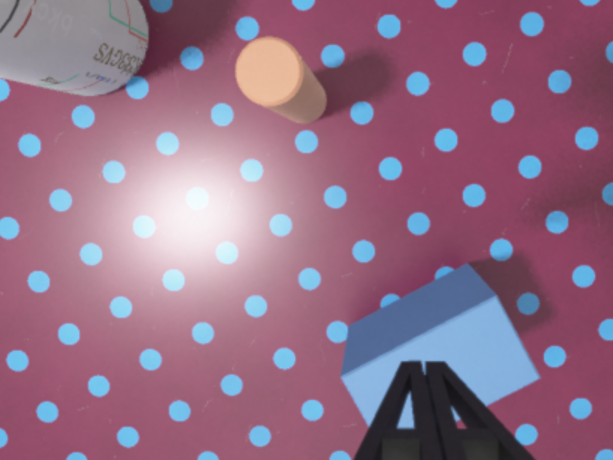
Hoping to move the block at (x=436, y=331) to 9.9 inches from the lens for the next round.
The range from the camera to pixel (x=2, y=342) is 11.5 inches.
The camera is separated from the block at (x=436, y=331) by 7.4 inches.
